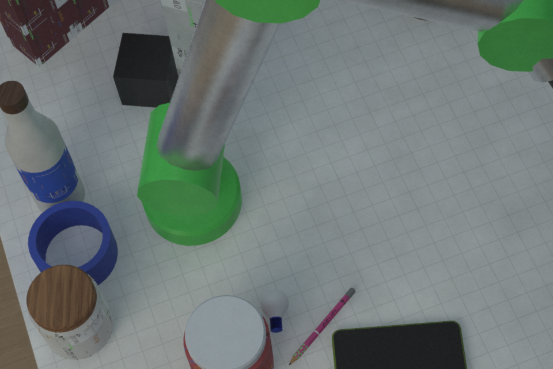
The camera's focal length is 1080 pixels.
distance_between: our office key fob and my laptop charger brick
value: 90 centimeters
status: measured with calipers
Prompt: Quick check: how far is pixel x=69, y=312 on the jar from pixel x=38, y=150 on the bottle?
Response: Roughly 17.6 centimeters in a straight line.

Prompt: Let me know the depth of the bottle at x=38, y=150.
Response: Depth: 115.9 centimeters.

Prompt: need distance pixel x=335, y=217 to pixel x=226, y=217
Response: Looks like 13 centimeters.

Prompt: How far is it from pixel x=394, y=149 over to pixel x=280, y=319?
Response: Approximately 26.1 centimeters.

